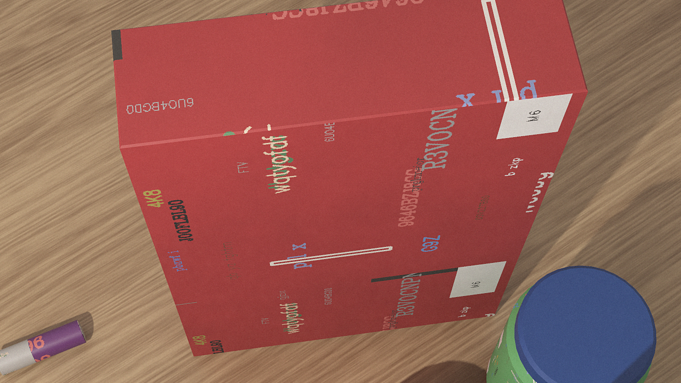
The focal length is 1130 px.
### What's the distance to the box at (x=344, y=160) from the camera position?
Roughly 45.4 cm.

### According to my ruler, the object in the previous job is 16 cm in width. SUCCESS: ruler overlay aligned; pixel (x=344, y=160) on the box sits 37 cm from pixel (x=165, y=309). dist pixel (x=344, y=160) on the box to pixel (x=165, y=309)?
The answer is 37 cm.

